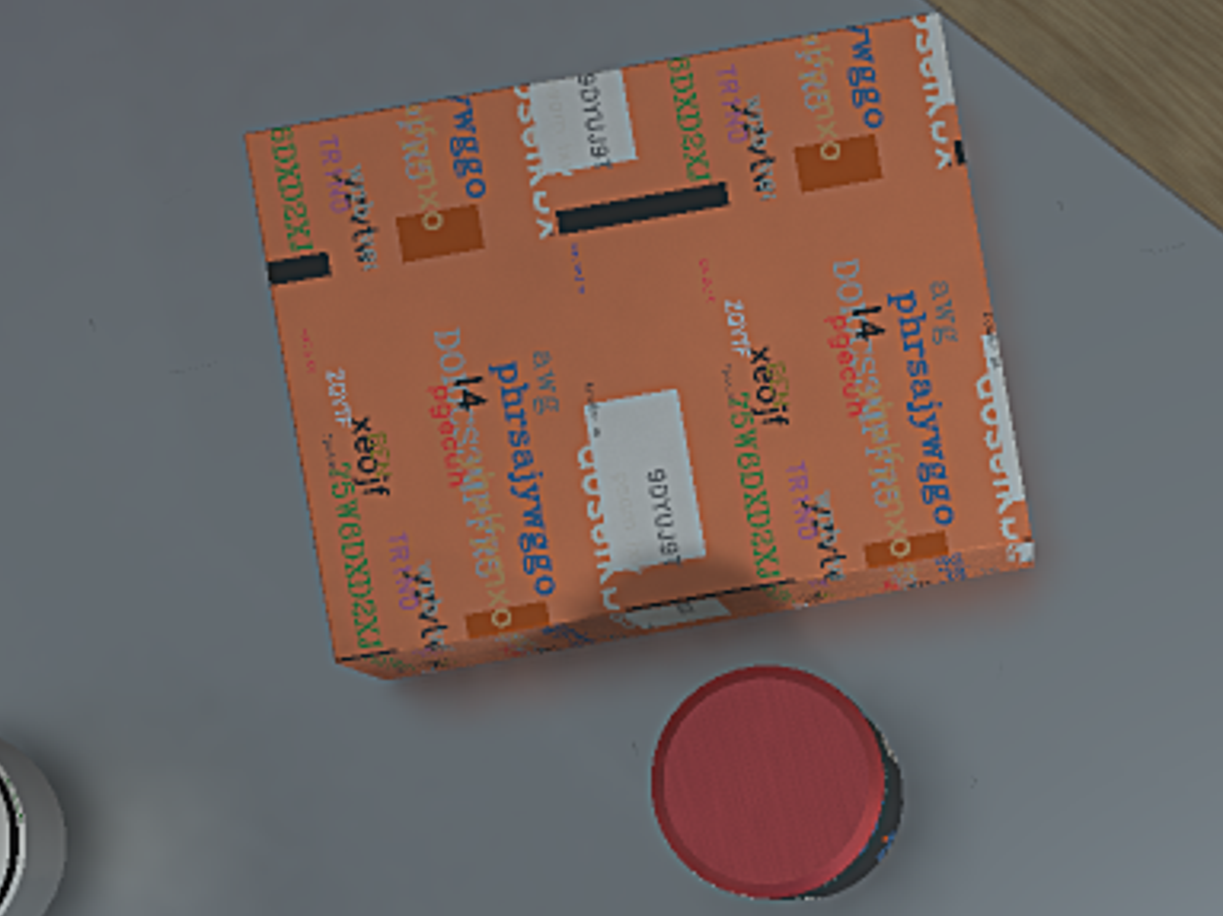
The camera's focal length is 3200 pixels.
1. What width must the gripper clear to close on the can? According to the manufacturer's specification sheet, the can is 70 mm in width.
70 mm
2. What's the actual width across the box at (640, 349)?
210 mm
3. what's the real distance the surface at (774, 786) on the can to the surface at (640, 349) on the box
148 mm
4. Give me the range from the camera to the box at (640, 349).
952 mm
